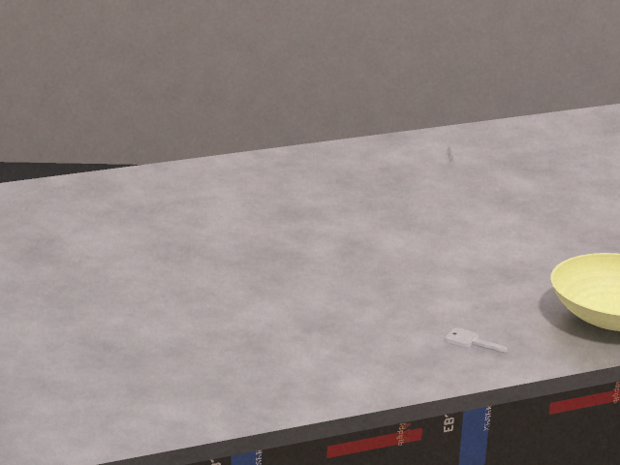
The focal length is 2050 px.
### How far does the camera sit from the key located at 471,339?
192cm

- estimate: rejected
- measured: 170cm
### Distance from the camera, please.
170cm

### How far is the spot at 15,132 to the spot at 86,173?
200cm

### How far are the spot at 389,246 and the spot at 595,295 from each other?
20cm

